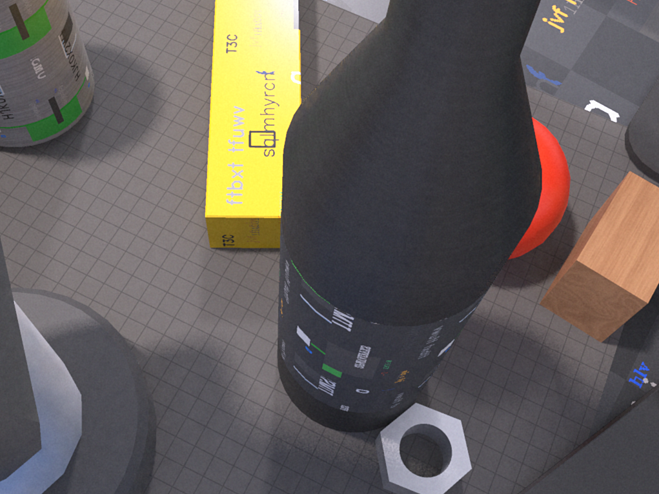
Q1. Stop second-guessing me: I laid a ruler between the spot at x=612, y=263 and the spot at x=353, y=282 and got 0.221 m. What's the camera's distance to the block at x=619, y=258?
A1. It's 0.424 m away.

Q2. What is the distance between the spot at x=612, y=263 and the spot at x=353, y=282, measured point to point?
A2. Straight line: 0.221 m.

